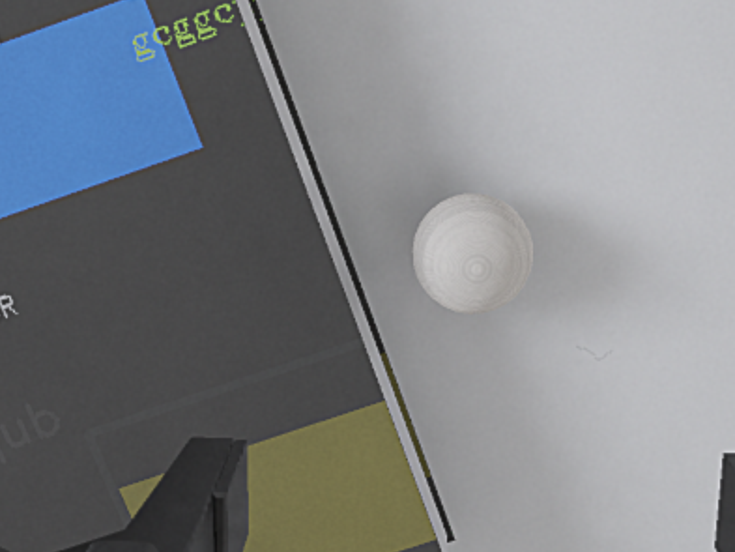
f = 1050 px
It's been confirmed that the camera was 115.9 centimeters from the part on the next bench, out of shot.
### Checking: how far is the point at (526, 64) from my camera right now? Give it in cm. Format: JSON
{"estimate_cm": 22.9}

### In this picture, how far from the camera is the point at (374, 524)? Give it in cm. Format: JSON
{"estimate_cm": 22.6}

